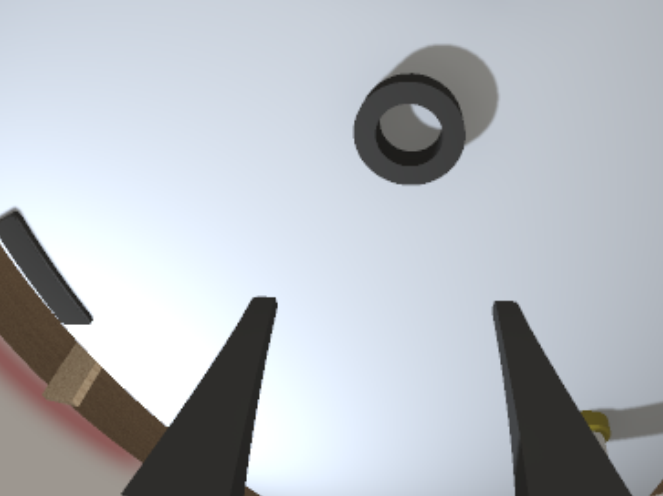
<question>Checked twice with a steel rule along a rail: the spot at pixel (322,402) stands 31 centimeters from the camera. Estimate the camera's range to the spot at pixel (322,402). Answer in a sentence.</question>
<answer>Seen from the camera, the spot at pixel (322,402) lies at a depth of 31 centimeters.</answer>
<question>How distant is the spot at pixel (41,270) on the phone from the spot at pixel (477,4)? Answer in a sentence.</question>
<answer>From the spot at pixel (41,270) on the phone to the spot at pixel (477,4) it is 37.3 centimeters.</answer>
